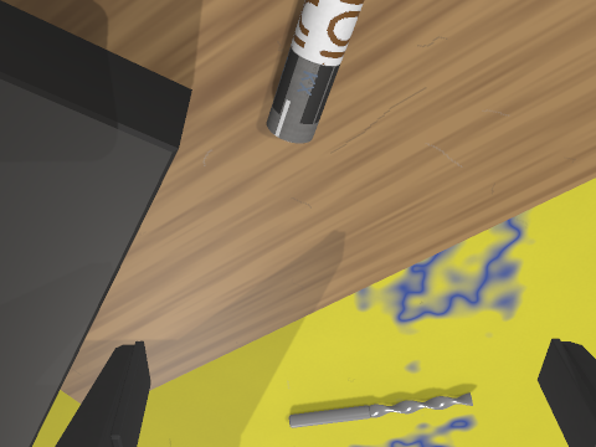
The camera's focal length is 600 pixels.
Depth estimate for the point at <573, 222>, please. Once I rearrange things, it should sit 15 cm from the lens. 15.7 cm.
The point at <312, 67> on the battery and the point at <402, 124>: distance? 3 cm.
